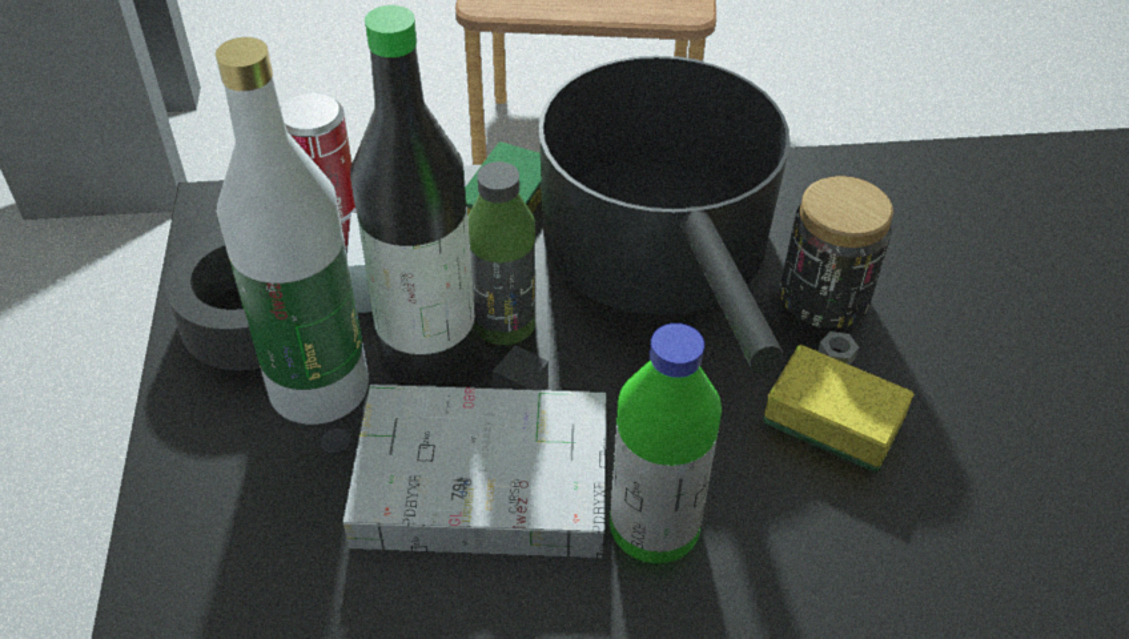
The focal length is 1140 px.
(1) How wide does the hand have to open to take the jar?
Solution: 7.1 cm
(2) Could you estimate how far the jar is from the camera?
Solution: 85.9 cm
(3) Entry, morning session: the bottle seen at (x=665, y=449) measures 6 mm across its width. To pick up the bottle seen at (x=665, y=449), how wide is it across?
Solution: About 6 cm, going by the photo. Is 6 mm a typo?
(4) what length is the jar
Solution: 11.9 cm
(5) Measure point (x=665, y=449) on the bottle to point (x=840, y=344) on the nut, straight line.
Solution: 28 cm
